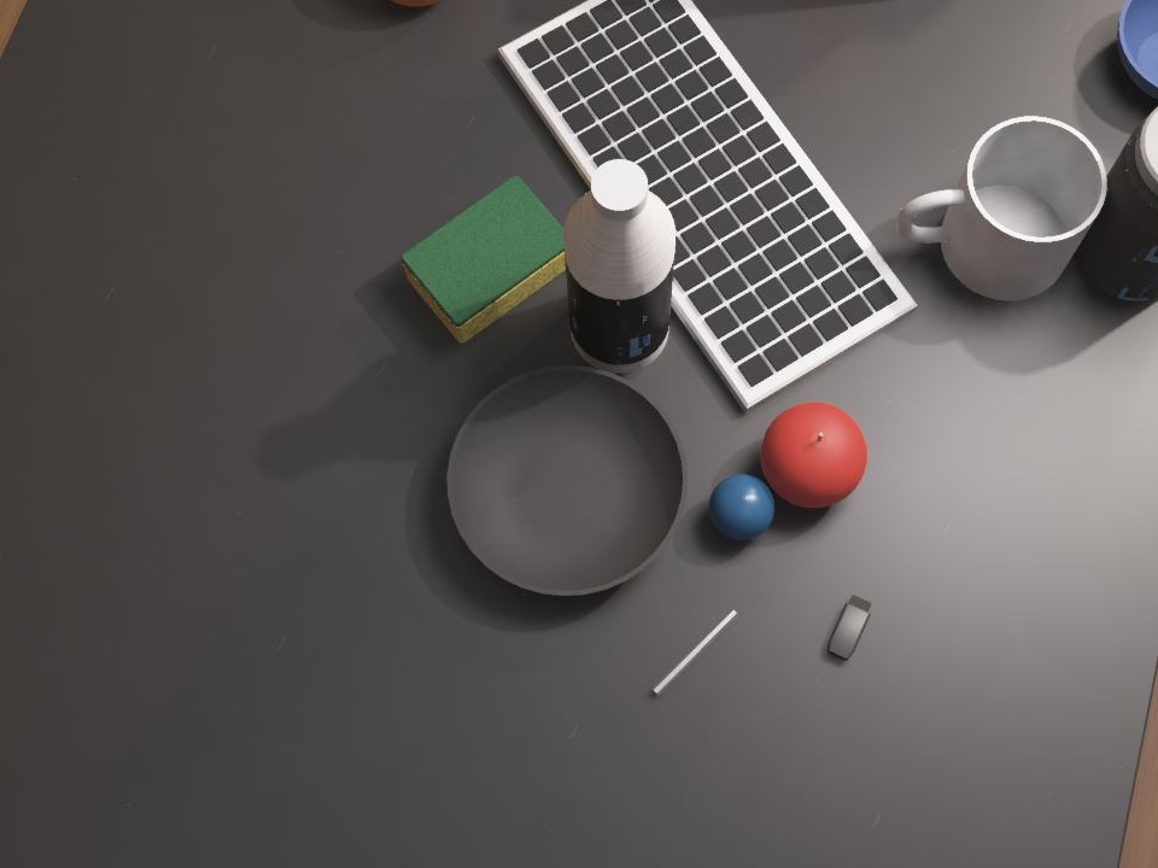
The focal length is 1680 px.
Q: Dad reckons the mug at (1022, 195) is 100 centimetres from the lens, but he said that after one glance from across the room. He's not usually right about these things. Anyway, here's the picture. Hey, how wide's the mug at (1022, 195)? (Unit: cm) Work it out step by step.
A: Depth ~ 104.6 cm
Endpoints: (952, 271), (1085, 138)
Size in the image = sqrt((1085 - 952)**2 + (271 - 138)**2) = 188 px
Physical size = depth * size in the image / focal length = 104.6 * 188 / 1680 = 11.7 cm
